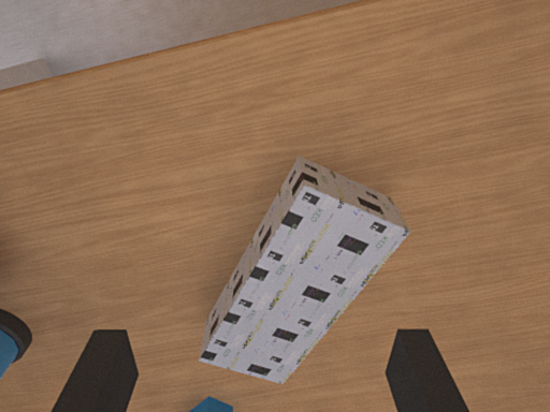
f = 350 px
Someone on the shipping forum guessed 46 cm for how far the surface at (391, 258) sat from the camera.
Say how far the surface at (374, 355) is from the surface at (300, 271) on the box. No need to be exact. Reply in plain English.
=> About 24 cm.
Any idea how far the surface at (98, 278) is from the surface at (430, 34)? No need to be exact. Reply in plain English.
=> I get 40 cm.
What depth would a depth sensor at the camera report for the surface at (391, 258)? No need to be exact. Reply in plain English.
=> It's 38 cm away.
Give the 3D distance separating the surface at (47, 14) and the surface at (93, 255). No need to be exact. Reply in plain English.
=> Roughly 77 cm in a straight line.
